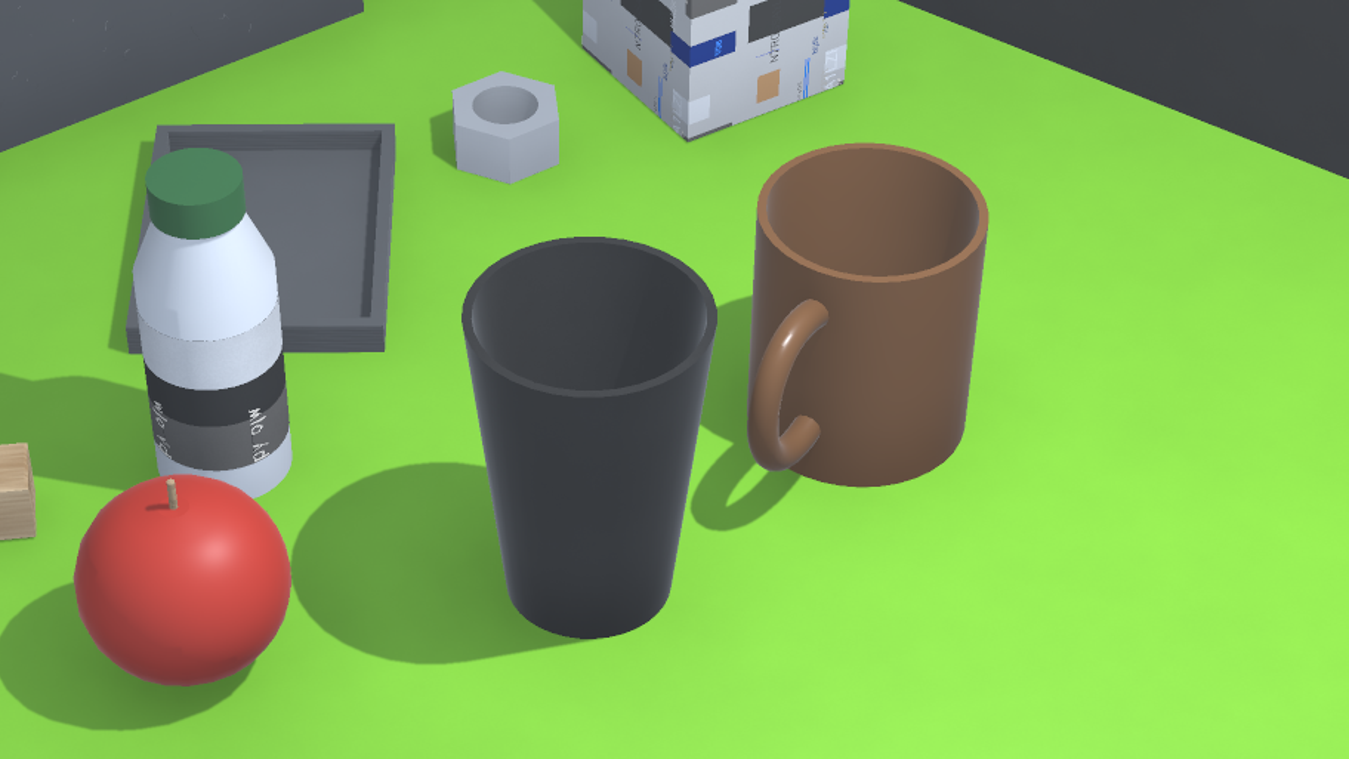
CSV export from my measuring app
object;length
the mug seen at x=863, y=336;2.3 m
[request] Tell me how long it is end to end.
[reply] About 0.113 m, going by the photo. Is 2.3 m a typo?
